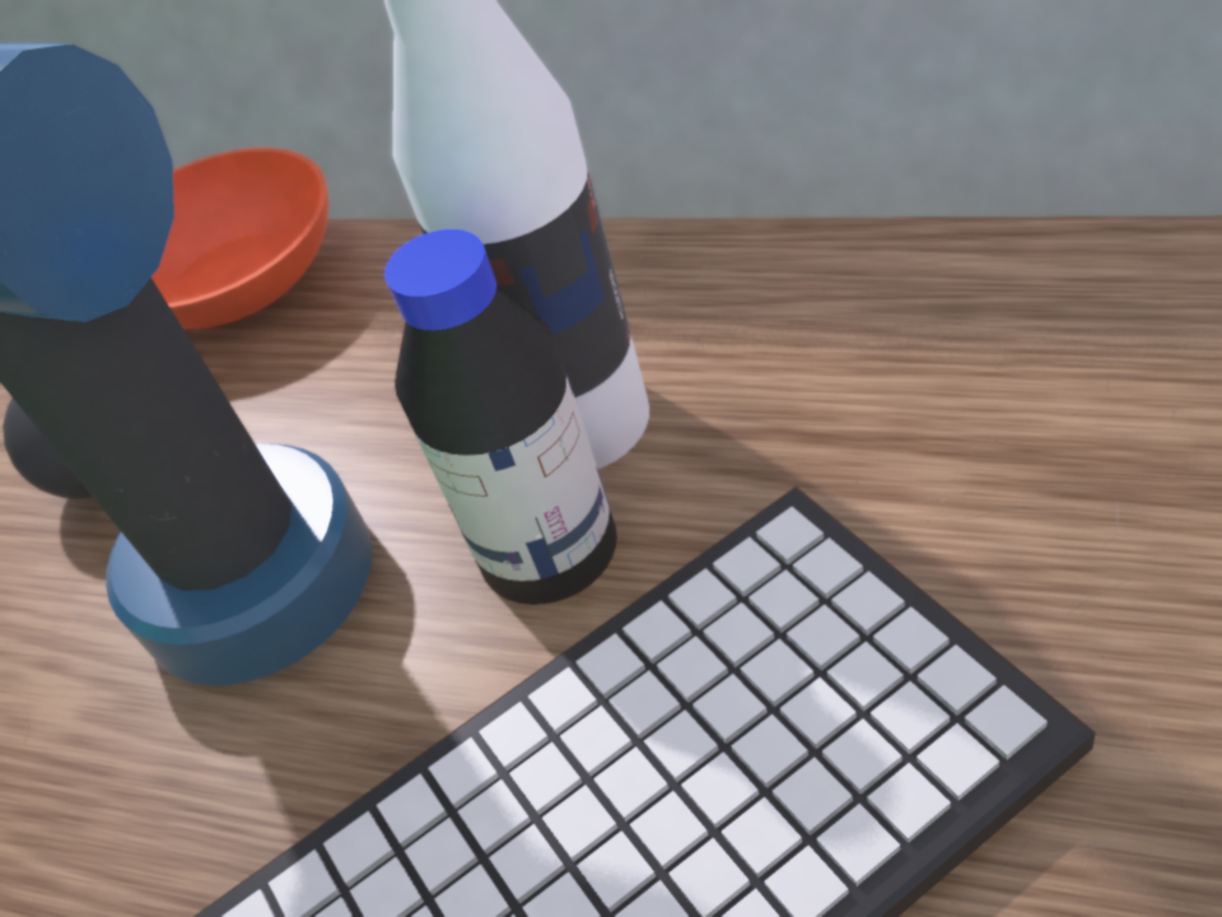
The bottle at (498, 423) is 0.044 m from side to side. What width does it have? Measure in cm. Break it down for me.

Actual span ≈ 4.4 cm (from the question)
So the width is 4.4 cm.
